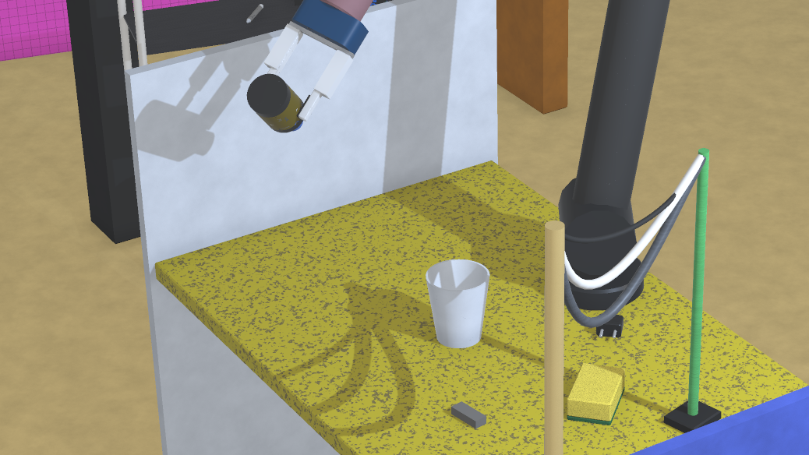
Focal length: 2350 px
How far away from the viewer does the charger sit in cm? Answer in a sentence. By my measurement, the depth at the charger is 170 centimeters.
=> The charger sits 170 centimeters from the camera.
